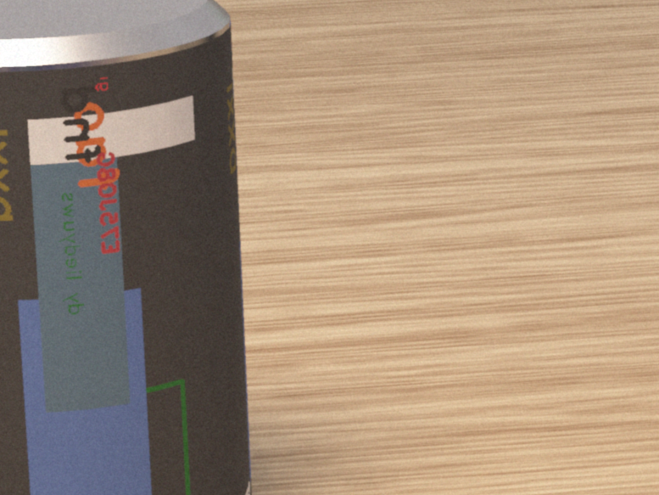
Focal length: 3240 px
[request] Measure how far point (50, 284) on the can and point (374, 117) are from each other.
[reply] About 42.6 cm apart.
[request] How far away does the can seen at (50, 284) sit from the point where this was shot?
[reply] It's about 58.9 cm away.
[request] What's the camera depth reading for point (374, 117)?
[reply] Close to 100.7 cm.
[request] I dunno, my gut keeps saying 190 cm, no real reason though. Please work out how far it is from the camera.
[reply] Looks like 100.7 cm.
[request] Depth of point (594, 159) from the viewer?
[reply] About 94.4 cm.
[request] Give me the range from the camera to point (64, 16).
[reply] About 60.1 cm from the camera.
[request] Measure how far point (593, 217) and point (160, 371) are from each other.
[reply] Close to 29.8 cm.
